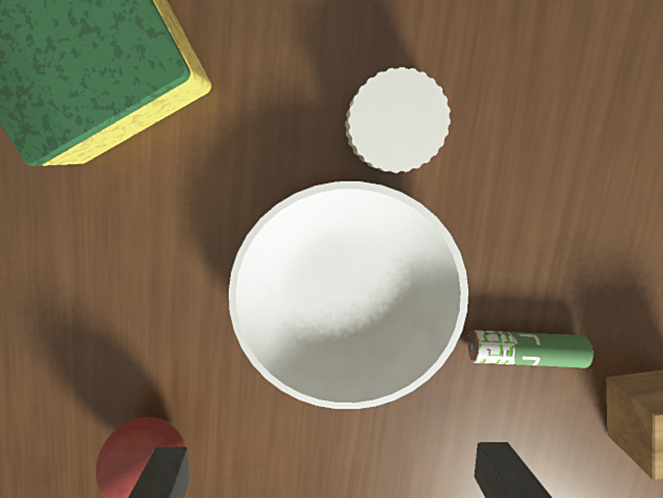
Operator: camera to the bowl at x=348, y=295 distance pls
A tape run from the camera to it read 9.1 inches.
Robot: Depth: 9.1 inches.
